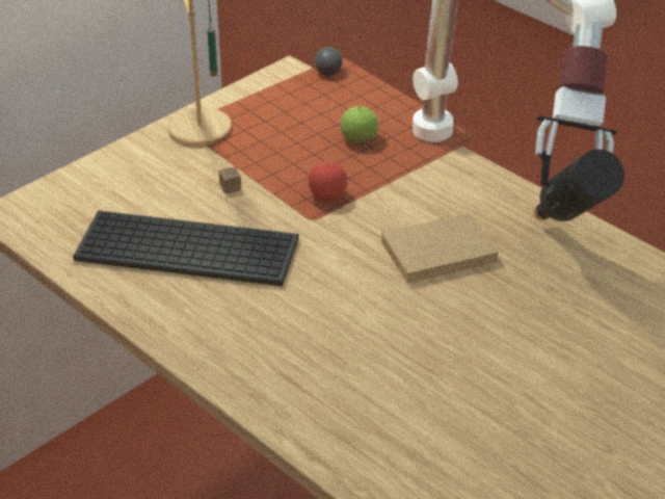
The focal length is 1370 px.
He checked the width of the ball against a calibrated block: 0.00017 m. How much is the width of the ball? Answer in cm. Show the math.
0.00017 m can't be right, so I'll go by the picture.
Depth ≈ 271.4 cm
Edges: (316, 67), (339, 55)
Apparent span = sqrt((339 - 316)^2 + (67 - 55)^2) = 26 px
True span = depth * apparent span / focal length = 271.4 * 26 / 1370 = 5.2 cm
